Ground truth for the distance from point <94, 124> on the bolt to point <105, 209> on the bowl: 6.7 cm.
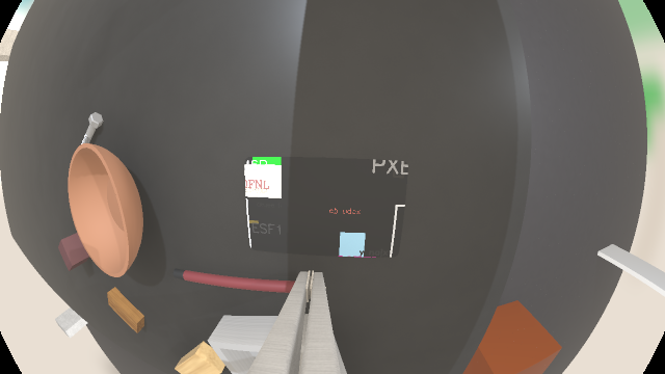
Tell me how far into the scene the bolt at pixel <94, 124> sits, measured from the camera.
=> 9.7 cm
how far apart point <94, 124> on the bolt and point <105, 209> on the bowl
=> 6.7 cm
